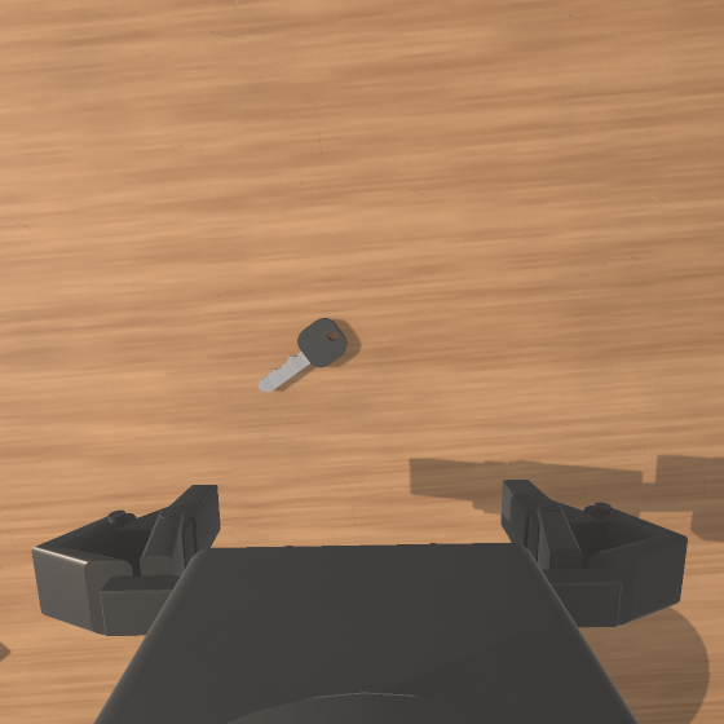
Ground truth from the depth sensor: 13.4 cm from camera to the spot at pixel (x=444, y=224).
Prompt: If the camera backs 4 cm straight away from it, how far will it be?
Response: Going by the figure you gave, it's 17.4 cm.

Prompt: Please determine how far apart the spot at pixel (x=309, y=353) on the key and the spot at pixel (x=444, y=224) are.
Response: 5.6 cm

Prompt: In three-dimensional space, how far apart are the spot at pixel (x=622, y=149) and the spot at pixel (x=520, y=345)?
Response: I get 6.2 cm.

